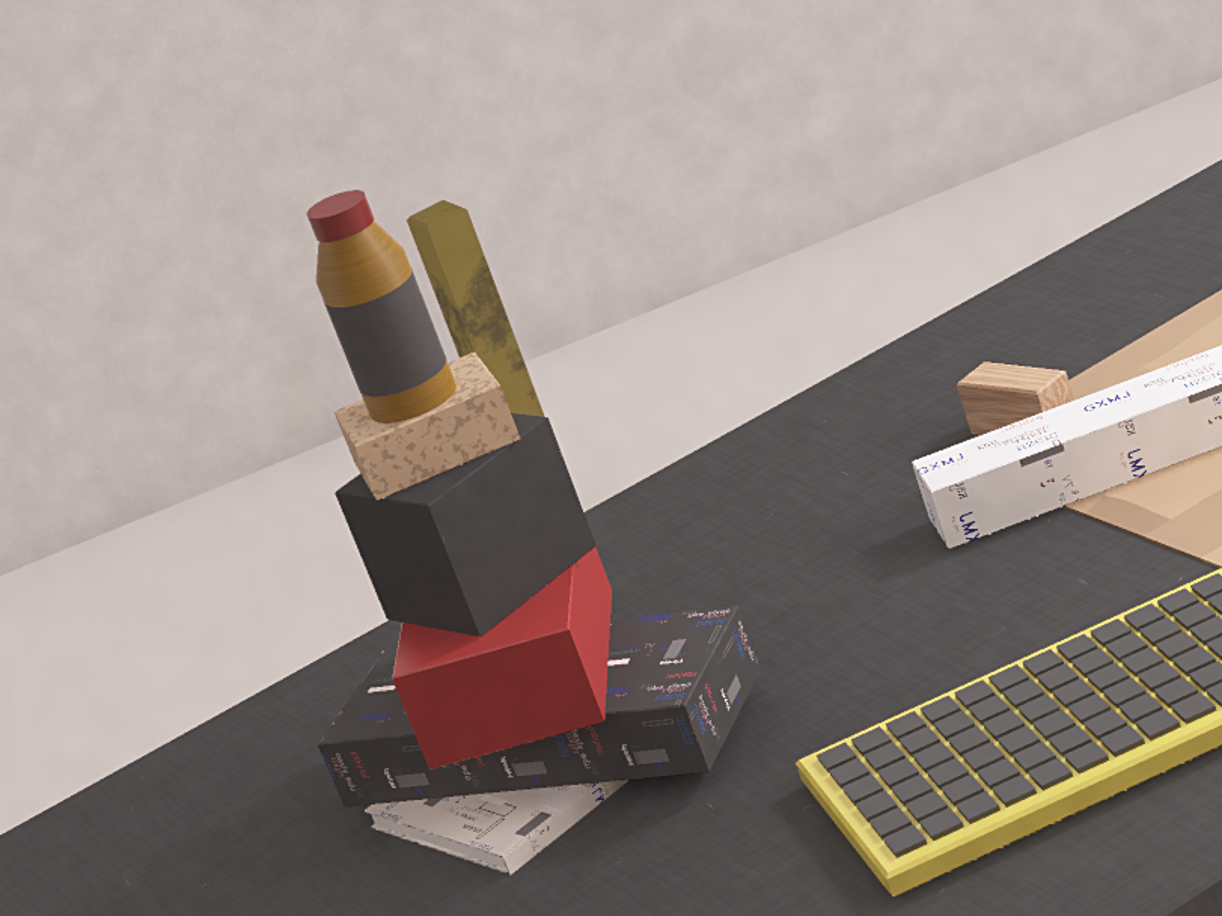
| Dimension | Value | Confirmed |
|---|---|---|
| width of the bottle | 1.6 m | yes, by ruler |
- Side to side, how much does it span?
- About 0.04 m, going by the photo. Is 1.6 m a typo?
